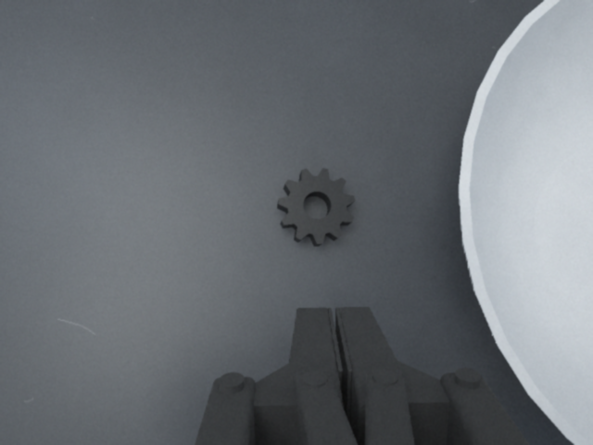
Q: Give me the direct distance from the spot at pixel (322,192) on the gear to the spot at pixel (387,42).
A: 7 cm.
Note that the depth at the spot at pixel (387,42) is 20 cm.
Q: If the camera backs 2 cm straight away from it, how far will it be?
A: 22 cm.
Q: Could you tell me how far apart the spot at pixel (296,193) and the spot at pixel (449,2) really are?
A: 11 cm.
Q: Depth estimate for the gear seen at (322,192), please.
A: 18 cm.
